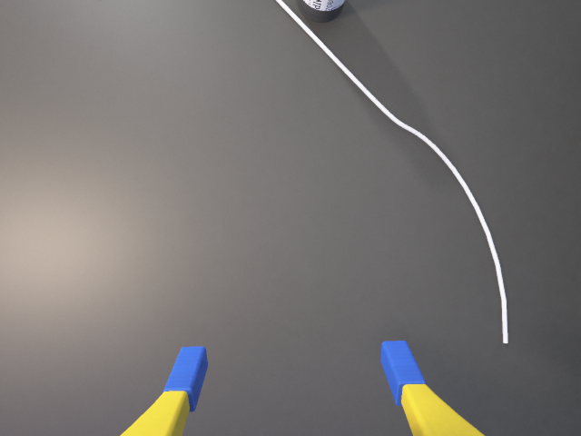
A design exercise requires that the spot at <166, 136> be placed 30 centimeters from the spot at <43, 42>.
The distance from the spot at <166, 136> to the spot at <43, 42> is 12 centimeters.
